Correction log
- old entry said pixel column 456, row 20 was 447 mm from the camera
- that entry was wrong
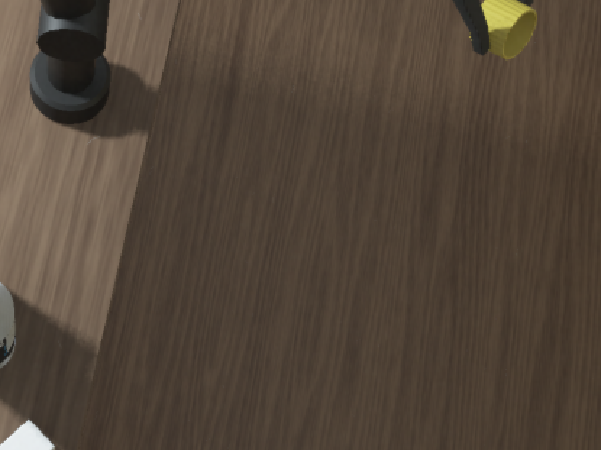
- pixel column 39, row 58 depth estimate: 1031 mm
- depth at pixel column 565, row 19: 2151 mm
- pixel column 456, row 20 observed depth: 2106 mm
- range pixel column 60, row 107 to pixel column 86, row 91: 27 mm
